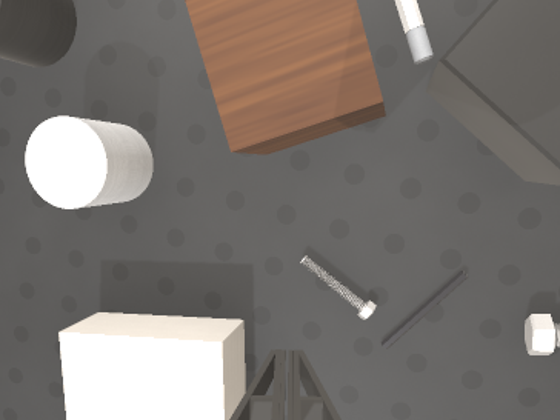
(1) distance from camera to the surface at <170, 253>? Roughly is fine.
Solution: 26 cm
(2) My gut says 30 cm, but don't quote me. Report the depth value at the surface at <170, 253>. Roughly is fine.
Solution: 26 cm
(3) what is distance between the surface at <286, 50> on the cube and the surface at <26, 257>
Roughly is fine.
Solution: 18 cm
